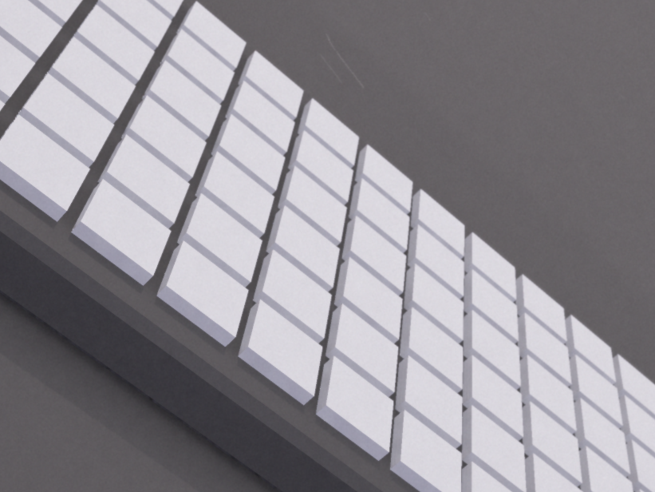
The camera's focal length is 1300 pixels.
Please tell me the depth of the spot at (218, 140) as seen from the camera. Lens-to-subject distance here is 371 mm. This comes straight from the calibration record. 371 mm
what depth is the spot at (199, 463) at 304 mm
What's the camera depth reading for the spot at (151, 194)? 323 mm
